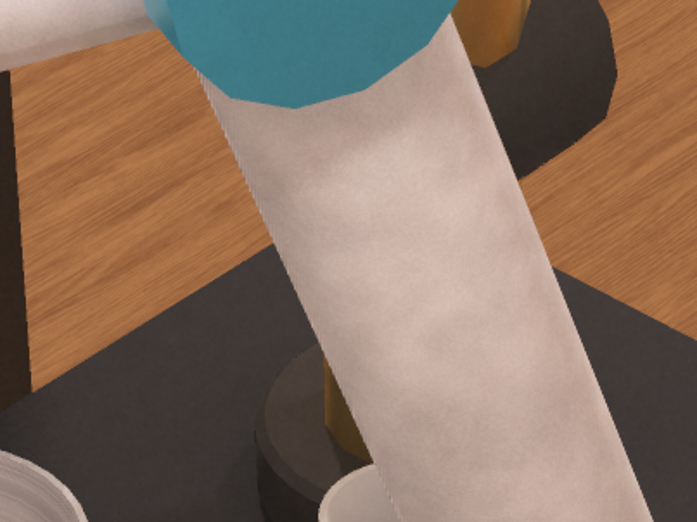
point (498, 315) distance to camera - 1296 mm.
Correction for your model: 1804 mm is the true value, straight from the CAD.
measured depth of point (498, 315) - 1804 mm.
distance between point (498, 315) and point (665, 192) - 2706 mm.
